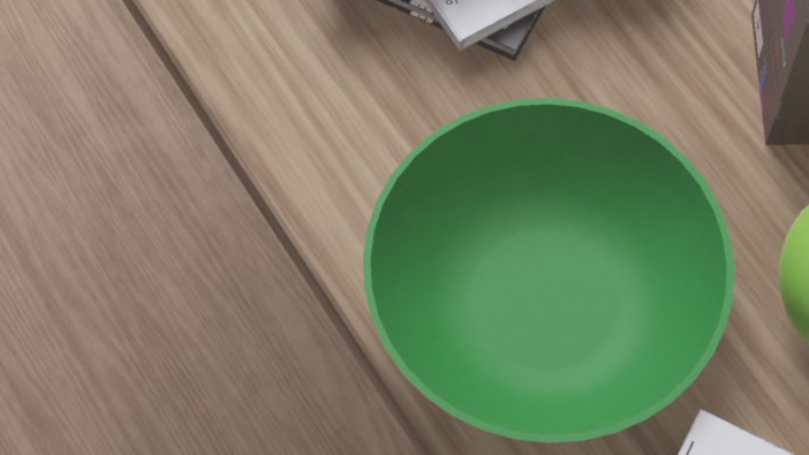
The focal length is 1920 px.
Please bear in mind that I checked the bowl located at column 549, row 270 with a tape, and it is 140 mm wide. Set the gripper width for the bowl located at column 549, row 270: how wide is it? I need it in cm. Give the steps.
True size = 14.0 cm, as given
There's nothing to calculate: the width is 14.0 cm.
